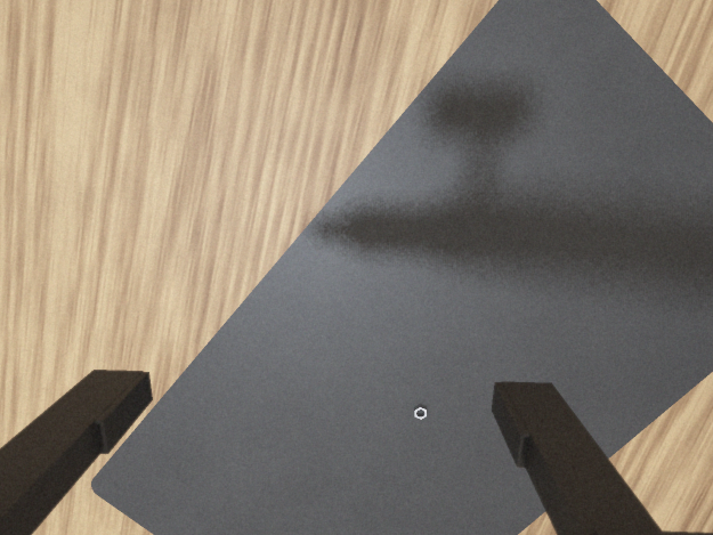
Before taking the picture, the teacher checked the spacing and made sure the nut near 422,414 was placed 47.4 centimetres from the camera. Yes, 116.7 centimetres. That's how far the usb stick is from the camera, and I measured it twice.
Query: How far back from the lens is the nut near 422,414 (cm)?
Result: 47.4 centimetres.
